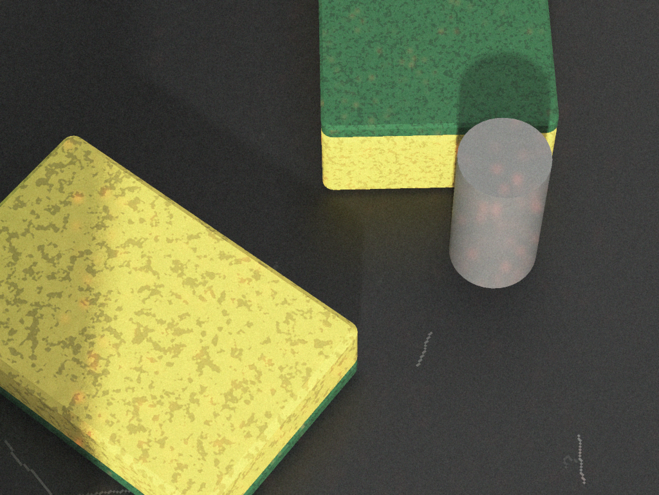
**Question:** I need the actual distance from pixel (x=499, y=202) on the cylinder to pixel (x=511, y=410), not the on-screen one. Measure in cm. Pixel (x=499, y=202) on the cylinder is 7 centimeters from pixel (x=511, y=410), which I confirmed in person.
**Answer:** 7

